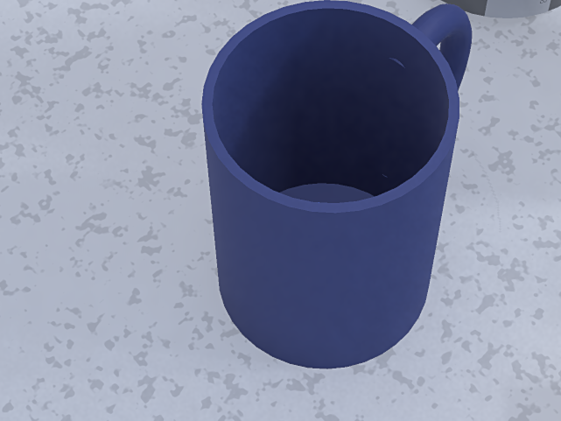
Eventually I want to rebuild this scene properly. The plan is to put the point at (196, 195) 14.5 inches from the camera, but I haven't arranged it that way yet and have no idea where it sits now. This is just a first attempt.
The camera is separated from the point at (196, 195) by 19.6 inches.
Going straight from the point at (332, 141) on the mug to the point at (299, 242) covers 3.4 inches.
